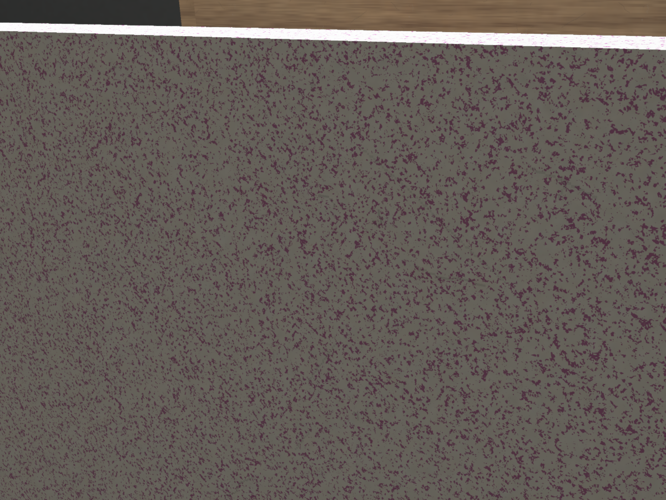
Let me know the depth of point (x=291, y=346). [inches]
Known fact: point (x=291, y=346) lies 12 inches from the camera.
12 inches
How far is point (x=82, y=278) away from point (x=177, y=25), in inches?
153 inches
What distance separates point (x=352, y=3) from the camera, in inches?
25 inches
